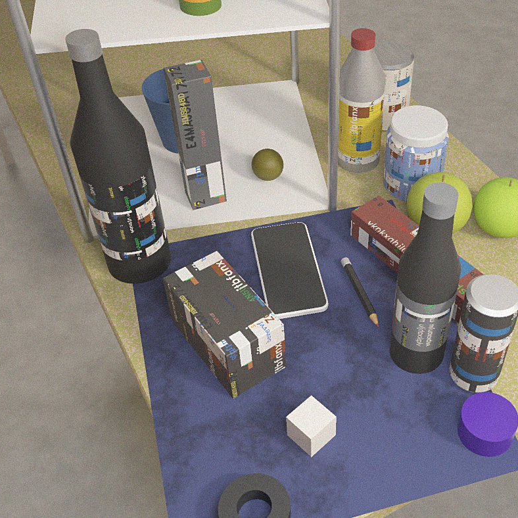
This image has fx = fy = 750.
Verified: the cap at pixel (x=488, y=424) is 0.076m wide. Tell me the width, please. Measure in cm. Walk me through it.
True span = 7.6 cm (your figure)
Answer: 7.6 cm
